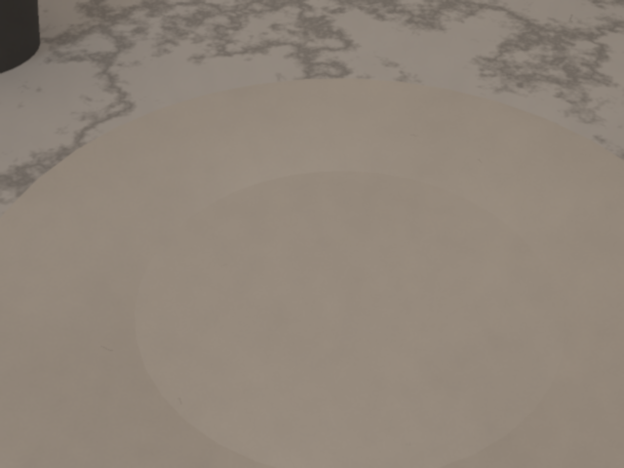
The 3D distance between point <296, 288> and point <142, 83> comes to 14.6 centimetres.
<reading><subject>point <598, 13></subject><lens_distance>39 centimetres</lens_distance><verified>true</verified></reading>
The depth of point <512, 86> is 33.5 centimetres.
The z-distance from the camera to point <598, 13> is 39 centimetres.
